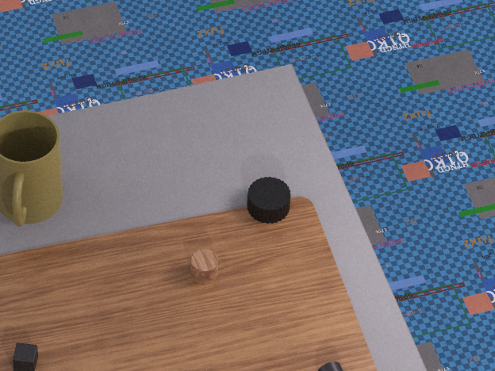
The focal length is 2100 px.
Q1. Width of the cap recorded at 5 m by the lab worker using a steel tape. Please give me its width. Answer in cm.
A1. It looks closer to 5 cm, so I'd double-check that 5 m.

